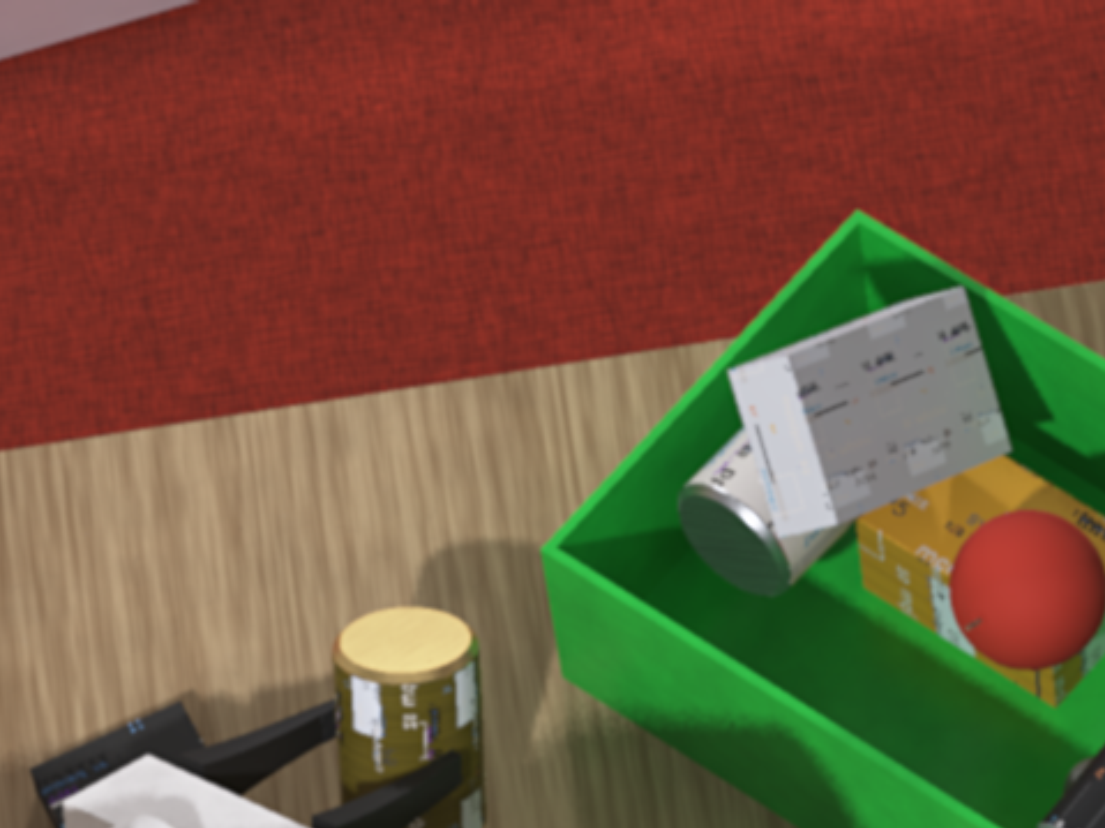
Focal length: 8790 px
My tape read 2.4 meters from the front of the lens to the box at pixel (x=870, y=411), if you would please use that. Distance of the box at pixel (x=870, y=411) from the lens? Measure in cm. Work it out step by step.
Distance from the camera = 240.0 cm (your figure)
There's nothing to calculate: the depth is 240.0 cm.
